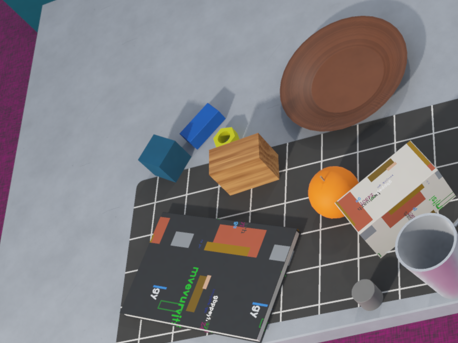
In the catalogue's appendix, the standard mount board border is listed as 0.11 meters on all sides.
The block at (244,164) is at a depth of 1.37 meters.
